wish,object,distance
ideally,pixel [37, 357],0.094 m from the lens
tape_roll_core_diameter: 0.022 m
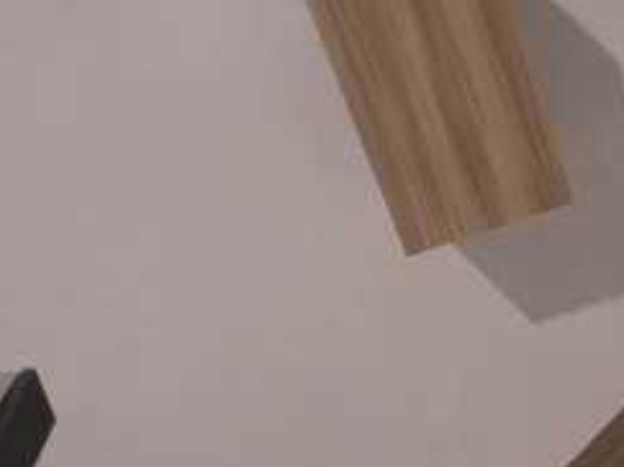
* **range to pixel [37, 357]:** 0.365 m.
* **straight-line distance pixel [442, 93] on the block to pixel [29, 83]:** 0.166 m.
